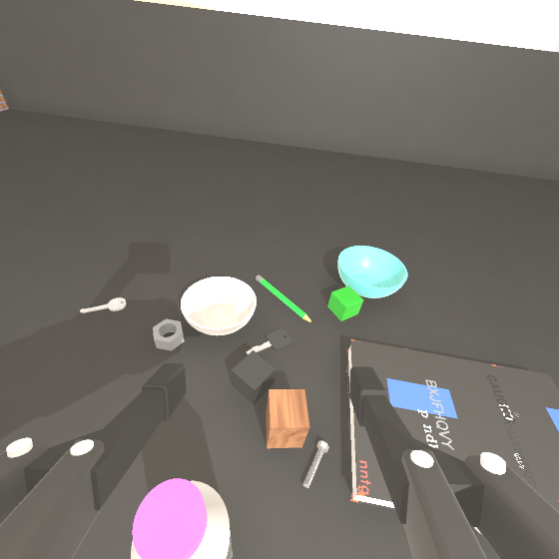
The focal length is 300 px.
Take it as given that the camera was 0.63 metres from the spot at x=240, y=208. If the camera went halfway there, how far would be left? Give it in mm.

315 millimeters

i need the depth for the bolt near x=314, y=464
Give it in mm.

roughly 270 millimeters

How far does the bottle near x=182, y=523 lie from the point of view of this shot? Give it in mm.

roughly 129 millimeters

